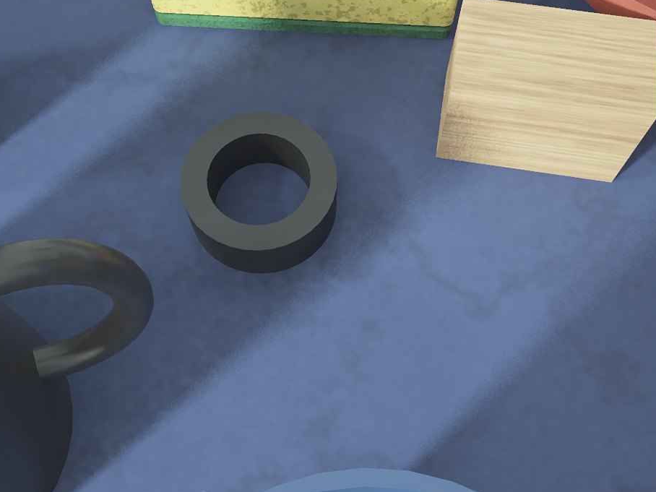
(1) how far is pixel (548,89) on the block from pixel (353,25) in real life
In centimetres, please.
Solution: roughly 8.3 centimetres
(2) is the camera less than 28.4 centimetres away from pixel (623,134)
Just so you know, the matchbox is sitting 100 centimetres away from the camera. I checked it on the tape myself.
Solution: yes
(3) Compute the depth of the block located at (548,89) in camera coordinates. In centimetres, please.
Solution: roughly 22.9 centimetres
